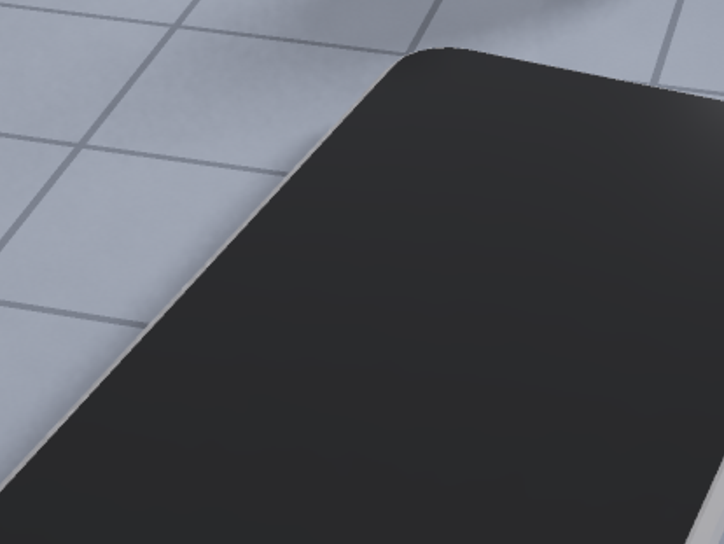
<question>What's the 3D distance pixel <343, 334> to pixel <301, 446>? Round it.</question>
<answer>0.02 meters</answer>
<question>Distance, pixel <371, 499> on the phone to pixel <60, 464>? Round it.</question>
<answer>0.04 meters</answer>
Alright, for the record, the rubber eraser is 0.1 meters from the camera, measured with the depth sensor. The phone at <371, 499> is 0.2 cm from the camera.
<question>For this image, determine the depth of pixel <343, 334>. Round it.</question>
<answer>0.22 meters</answer>
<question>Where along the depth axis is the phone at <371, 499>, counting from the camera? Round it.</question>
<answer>It looks closer to 0.2 meters, so I'd double-check that 0.2 cm.</answer>
